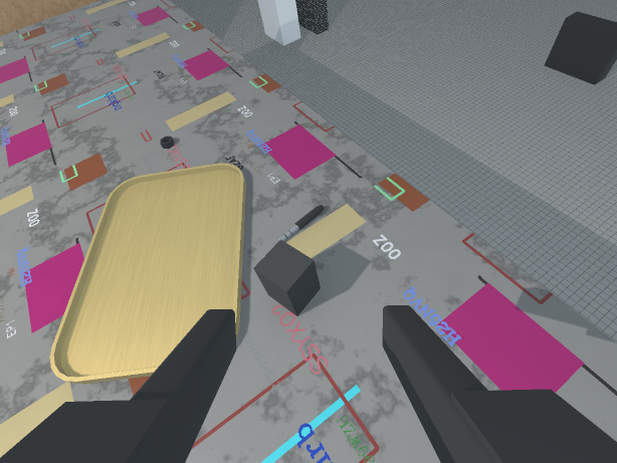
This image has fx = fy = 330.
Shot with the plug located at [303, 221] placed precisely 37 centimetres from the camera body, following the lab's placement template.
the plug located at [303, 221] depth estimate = 37 centimetres.
